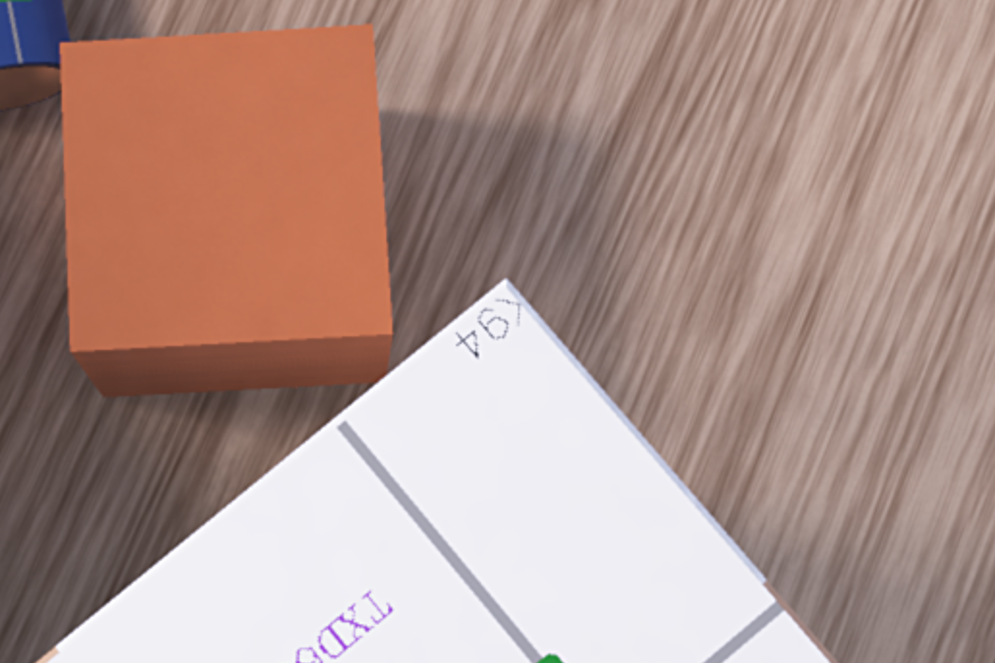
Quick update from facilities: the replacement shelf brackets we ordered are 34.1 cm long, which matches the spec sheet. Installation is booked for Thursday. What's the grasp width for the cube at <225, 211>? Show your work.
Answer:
Depth ≈ 34.6 cm
Opposite edges: (66, 222), (382, 202)
Size in pixels = sqrt((382 - 66)^2 + (222 - 202)^2) = 317 px
Focal length ≈ 2220 px
Actual size = depth * size in pixels / focal length = 34.6 * 317 / 2220 = 4.9 cm
